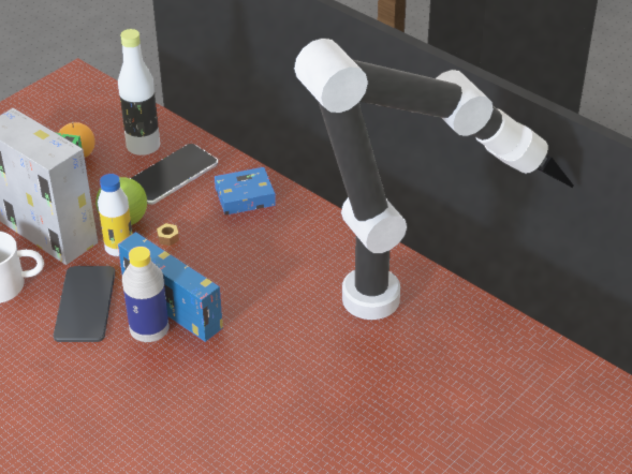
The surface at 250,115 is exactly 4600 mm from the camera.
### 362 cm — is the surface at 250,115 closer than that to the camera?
No

